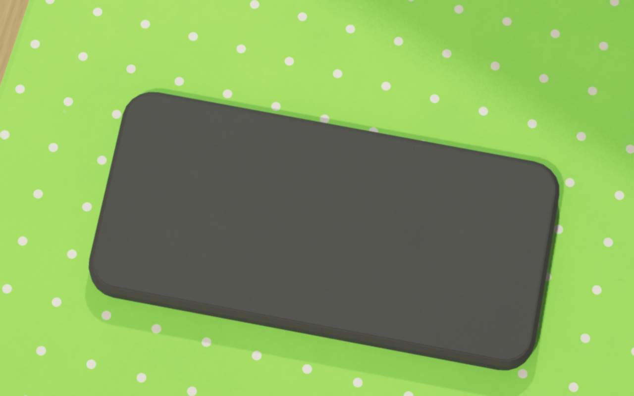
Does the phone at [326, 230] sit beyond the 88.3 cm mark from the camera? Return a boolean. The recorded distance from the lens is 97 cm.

true

